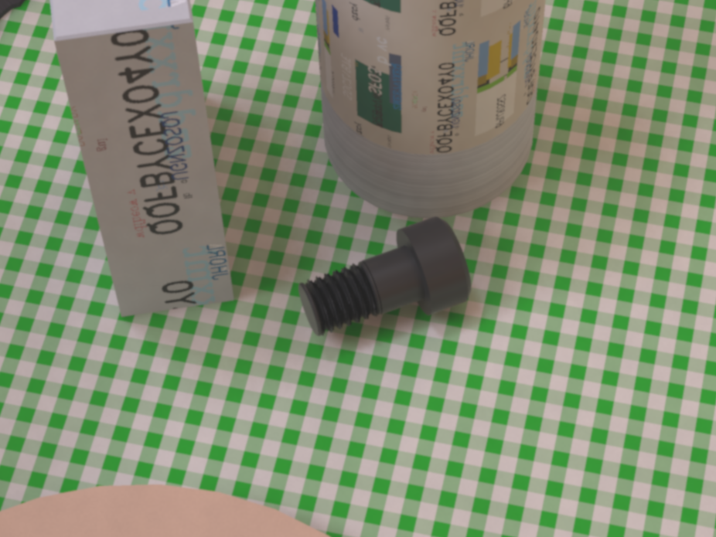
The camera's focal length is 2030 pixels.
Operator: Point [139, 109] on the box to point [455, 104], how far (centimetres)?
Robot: 11.4 centimeters
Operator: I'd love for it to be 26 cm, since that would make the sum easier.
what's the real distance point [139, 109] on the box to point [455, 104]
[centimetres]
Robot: 11.4 centimeters
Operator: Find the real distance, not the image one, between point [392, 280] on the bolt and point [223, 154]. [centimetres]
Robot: 9.4 centimeters
